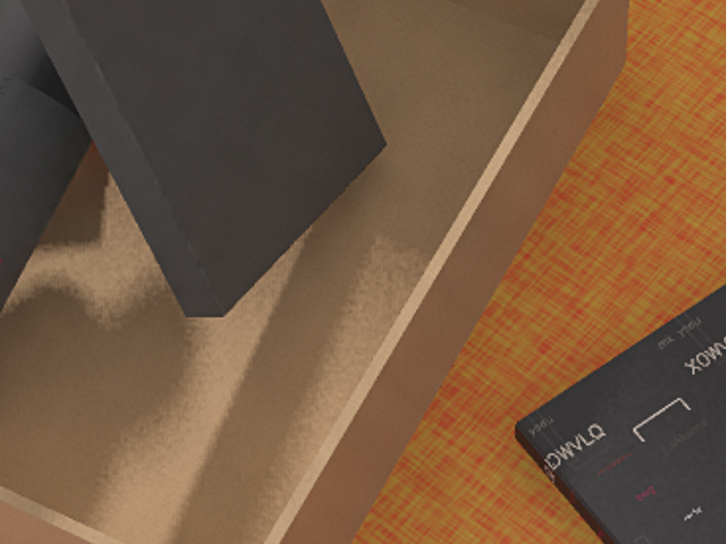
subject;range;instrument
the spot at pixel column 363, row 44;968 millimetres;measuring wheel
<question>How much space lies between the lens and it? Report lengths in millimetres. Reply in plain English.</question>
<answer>It's 968 millimetres.</answer>
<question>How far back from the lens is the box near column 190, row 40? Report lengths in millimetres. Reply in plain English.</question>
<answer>Depth: 848 millimetres.</answer>
